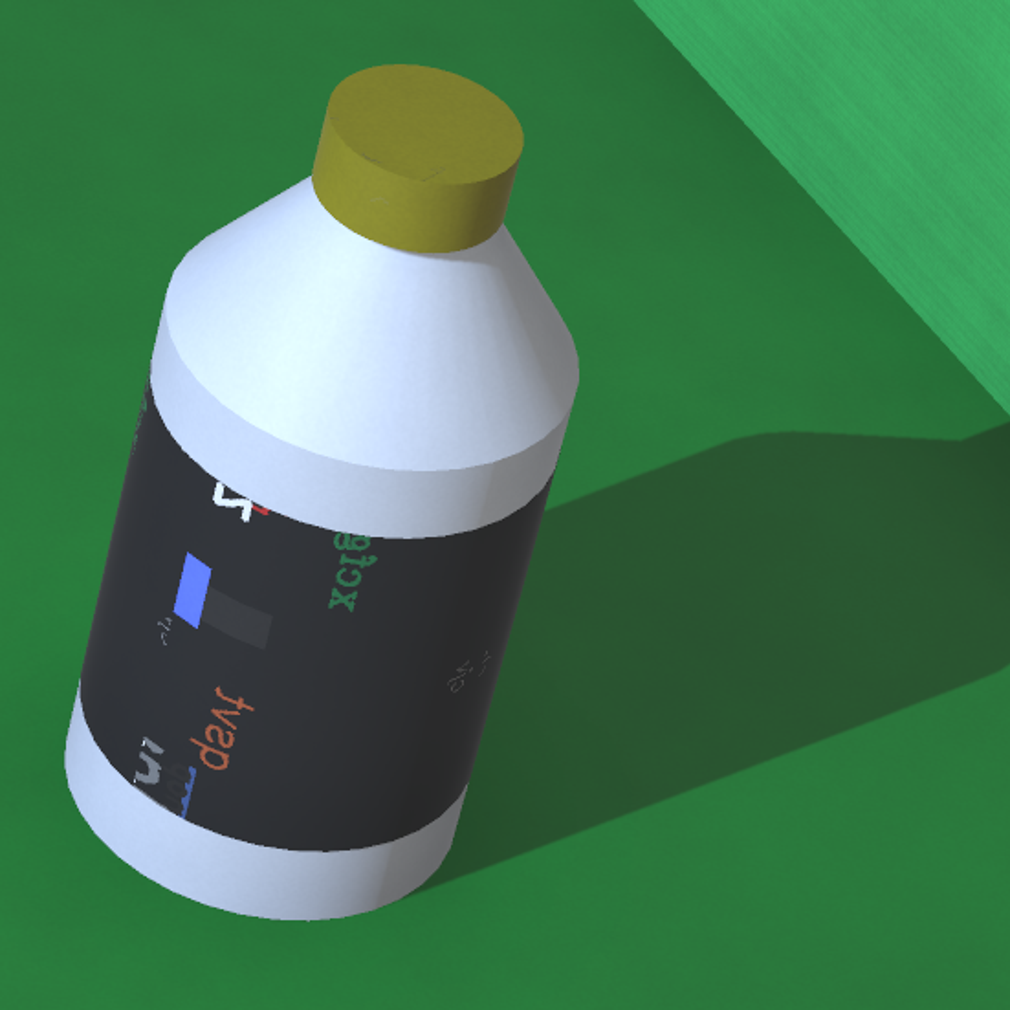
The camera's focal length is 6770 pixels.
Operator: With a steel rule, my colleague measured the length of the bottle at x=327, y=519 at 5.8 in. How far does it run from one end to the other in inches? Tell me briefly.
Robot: 5.8 in.
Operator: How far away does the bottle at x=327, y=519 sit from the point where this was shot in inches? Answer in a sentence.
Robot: The depth is 41.9 in.
